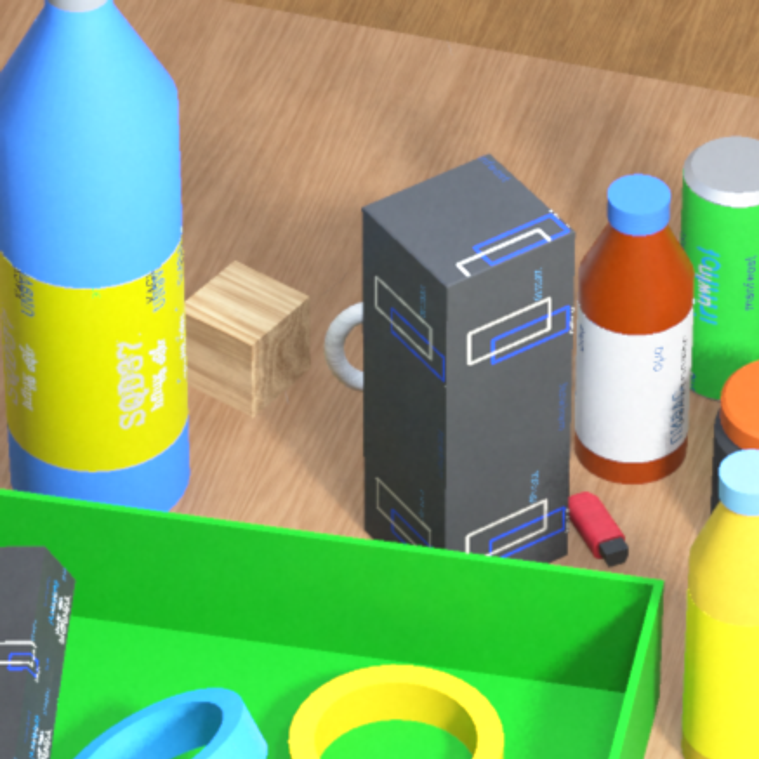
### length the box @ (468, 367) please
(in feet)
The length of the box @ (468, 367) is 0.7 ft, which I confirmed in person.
0.7 ft

